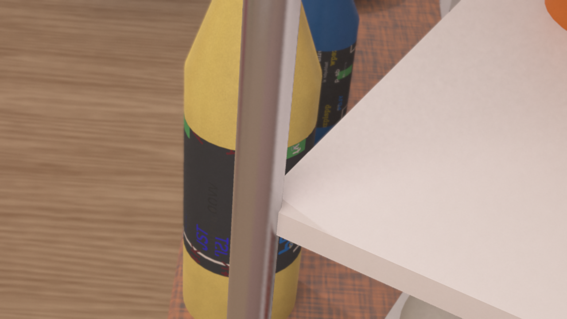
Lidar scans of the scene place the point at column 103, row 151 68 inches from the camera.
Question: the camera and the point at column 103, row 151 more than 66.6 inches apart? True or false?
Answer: true

